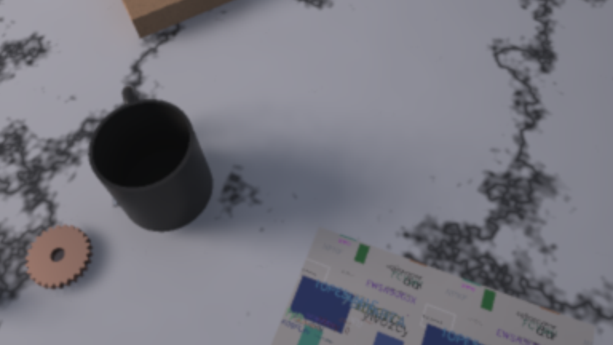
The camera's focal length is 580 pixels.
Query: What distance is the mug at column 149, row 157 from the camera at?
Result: 49.9 cm
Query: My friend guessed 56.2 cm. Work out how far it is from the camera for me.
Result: 49.9 cm
